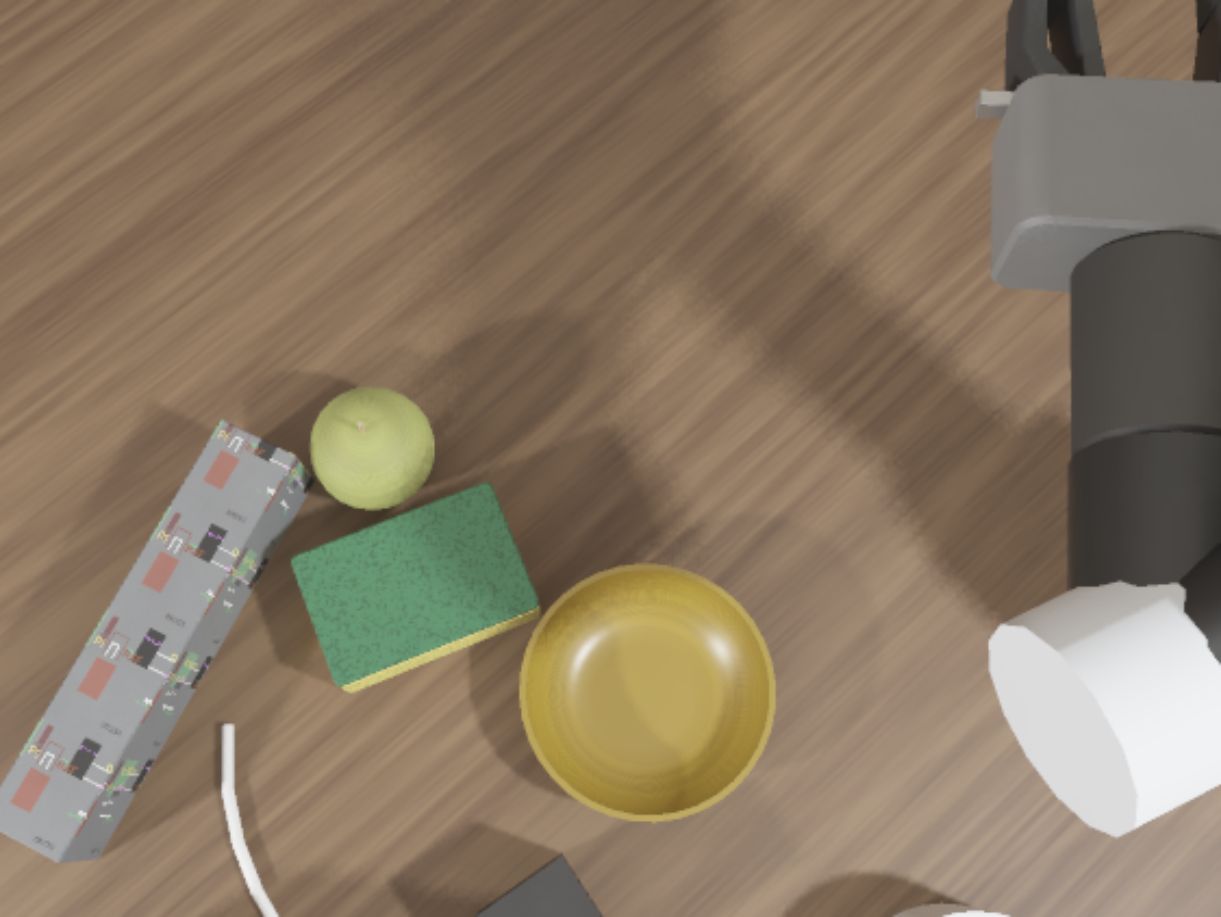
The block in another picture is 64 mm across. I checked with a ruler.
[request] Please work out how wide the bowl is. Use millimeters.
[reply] around 121 mm
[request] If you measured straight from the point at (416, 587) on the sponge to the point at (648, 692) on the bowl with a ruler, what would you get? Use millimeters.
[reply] around 125 mm
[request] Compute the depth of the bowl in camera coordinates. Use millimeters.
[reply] around 587 mm
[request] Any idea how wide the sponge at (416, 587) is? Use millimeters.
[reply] around 70 mm
